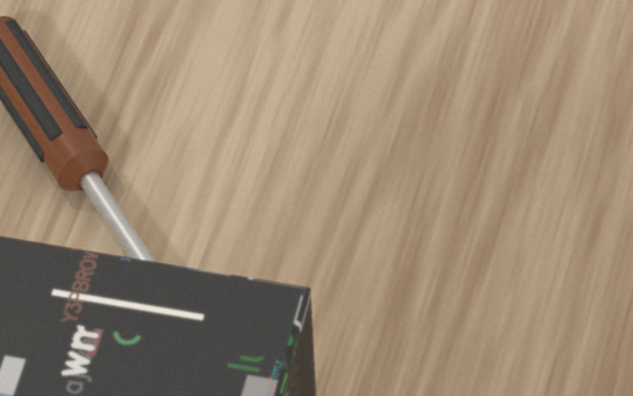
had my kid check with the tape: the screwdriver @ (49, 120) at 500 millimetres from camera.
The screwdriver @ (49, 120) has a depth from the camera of 500 millimetres.
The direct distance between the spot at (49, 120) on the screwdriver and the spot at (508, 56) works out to 88 millimetres.
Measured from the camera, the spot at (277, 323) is 310 millimetres away.
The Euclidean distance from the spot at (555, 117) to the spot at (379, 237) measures 43 millimetres.
